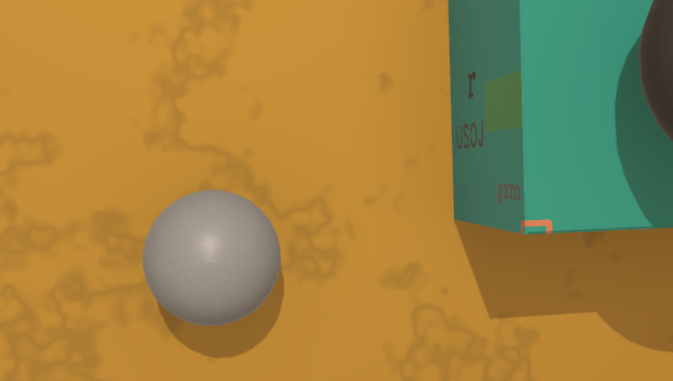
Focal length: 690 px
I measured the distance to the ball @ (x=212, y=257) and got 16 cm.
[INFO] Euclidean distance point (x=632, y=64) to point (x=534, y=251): 7.1 cm
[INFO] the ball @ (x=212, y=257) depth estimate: 16 cm
